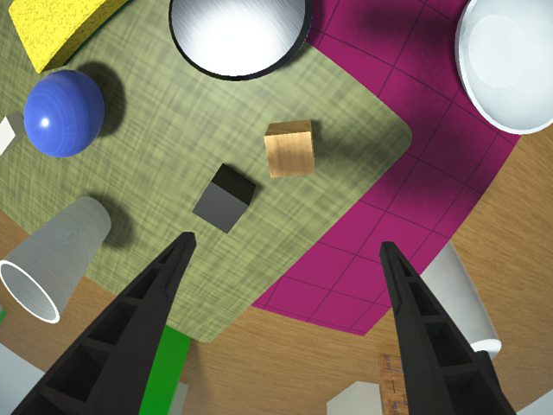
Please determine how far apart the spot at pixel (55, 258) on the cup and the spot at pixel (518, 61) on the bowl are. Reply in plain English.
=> approx 38.3 centimetres
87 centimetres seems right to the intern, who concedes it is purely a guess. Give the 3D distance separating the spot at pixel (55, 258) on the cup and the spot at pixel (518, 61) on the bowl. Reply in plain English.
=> I'd say 38.3 centimetres.
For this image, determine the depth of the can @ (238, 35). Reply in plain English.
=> Maybe 14.9 centimetres.
